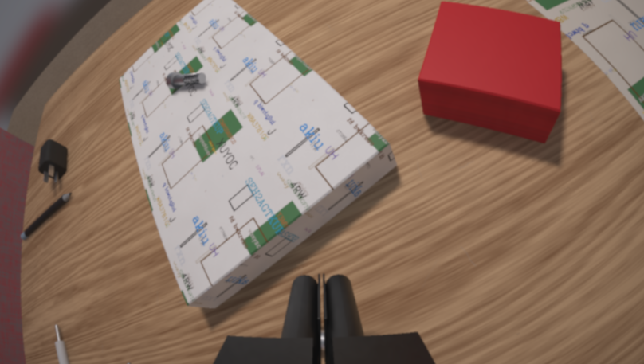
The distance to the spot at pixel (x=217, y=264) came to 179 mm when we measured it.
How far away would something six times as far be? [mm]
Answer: 1074
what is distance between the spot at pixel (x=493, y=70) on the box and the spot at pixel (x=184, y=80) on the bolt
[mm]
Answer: 219
